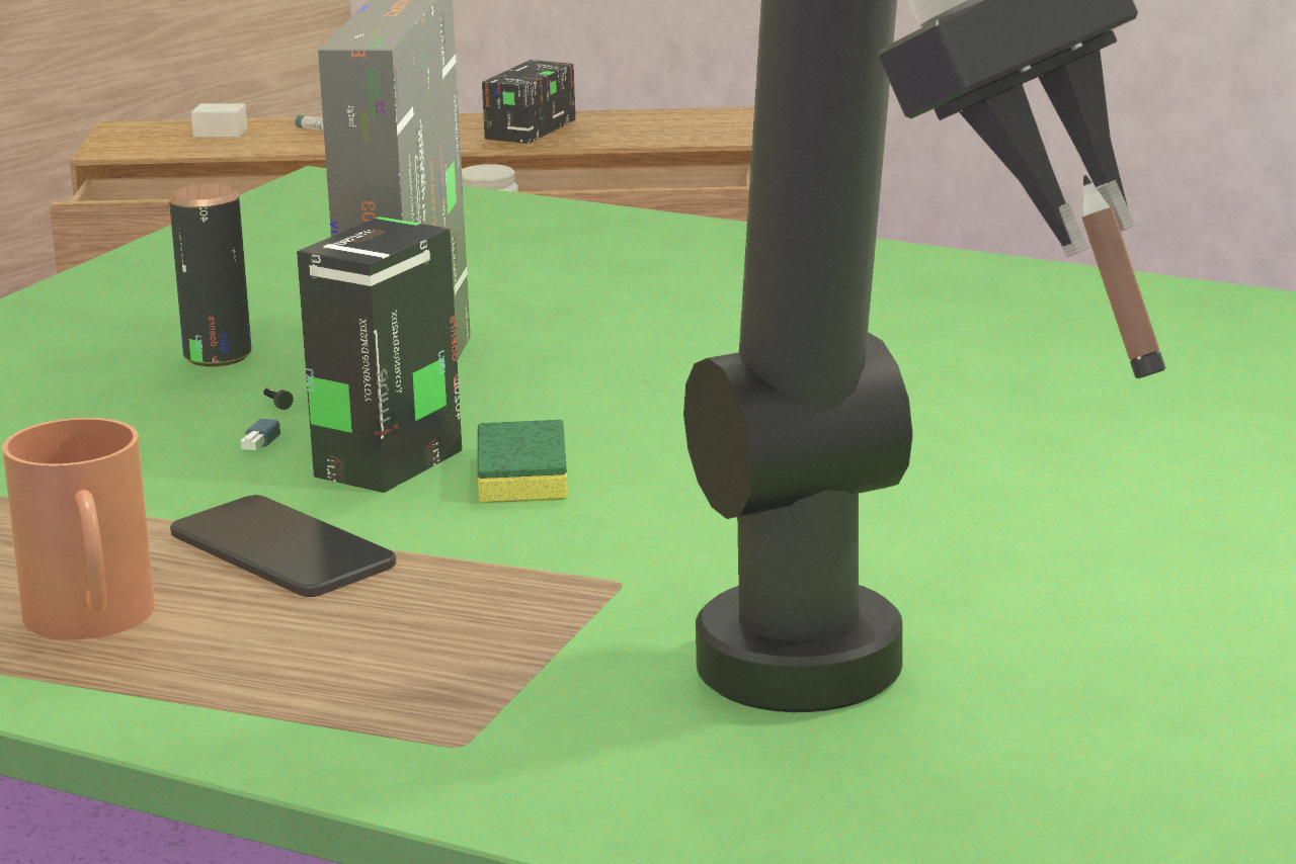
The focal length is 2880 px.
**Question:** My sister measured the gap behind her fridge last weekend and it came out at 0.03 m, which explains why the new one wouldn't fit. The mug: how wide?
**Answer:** The physical width of the mug comes out to 0.08 m.

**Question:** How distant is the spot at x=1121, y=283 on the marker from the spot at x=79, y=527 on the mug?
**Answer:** As the crow flies, the spot at x=79, y=527 on the mug to the spot at x=1121, y=283 on the marker is 0.72 m.

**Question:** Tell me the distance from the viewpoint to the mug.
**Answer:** In camera coordinates, the mug has a depth of 1.73 m.

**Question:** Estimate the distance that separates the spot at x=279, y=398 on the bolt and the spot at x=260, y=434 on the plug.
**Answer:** A straight line from the spot at x=279, y=398 on the bolt to the spot at x=260, y=434 on the plug would be 0.07 m long.

